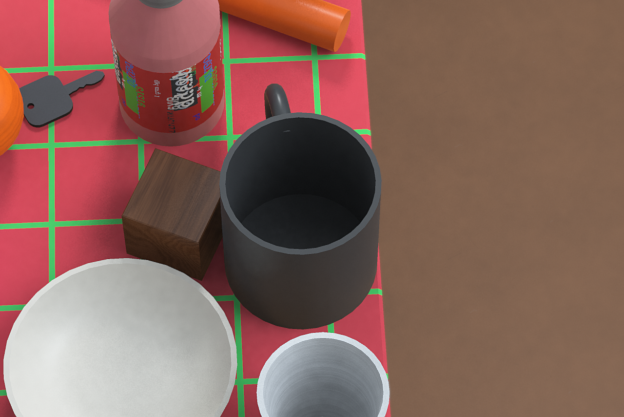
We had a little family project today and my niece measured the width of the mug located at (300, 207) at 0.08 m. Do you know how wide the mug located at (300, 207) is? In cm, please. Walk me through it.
Actual size ≈ 8.0 cm (your figure)
There's nothing to calculate: the width is 8.0 cm.
